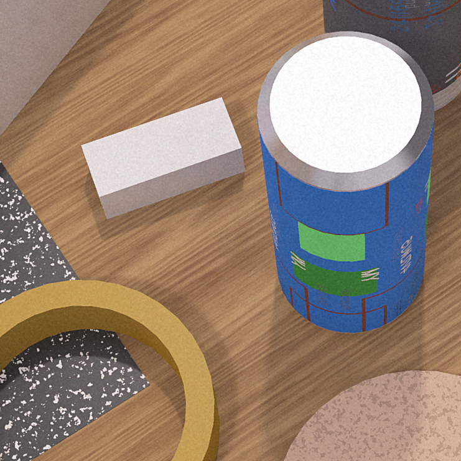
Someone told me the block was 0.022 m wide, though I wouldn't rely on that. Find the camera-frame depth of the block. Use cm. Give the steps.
Physical size ≈ 2.9 cm
Edges: (152, 121), (177, 194)
Size in pixels = √((177 − 152)² + (194 − 121)²) = 77 px
Focal length ≈ 1890 px
Distance = focal length × physical size ÷ size in pixels = 1890 × 2.9 ÷ 77 = 71.2 cm
